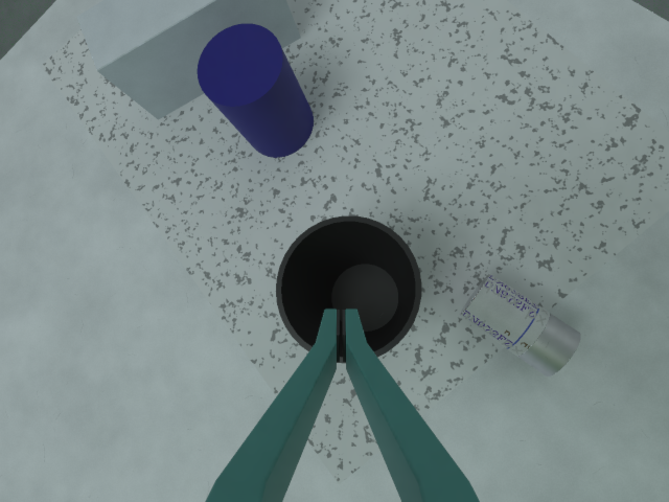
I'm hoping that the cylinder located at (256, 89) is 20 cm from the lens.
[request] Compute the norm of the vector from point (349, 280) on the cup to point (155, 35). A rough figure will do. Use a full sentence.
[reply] The vector from point (349, 280) on the cup to point (155, 35) has a length of 21 cm.
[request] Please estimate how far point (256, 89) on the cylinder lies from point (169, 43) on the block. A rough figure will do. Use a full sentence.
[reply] A string stretched from point (256, 89) on the cylinder to point (169, 43) on the block would measure 9 cm.
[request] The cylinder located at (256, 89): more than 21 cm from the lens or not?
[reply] yes
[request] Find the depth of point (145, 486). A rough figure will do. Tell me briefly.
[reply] In camera coordinates, point (145, 486) has a depth of 30 cm.
